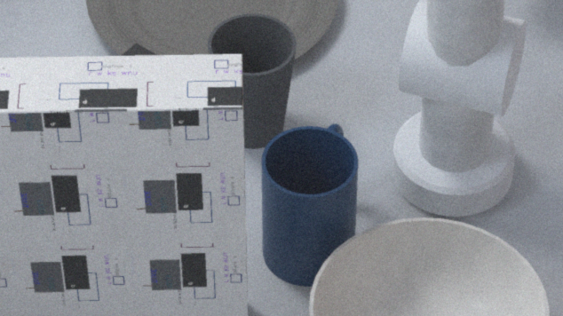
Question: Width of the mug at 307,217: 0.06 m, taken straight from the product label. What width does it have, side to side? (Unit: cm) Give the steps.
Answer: Actual size = 6.0 cm (from the question)
So the width is 6.0 cm.
